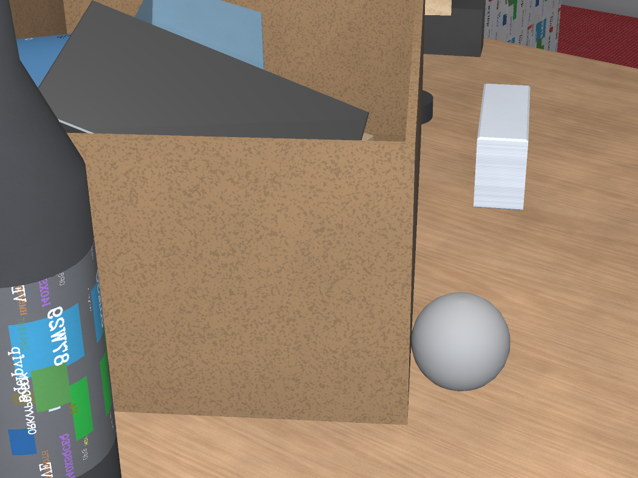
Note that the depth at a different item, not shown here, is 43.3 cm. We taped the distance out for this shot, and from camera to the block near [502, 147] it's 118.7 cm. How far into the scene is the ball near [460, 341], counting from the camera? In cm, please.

90.2 cm

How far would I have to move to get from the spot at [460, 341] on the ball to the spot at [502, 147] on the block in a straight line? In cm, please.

33.8 cm

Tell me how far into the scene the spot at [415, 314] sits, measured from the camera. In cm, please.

104.8 cm

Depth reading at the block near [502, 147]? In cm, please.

118.7 cm

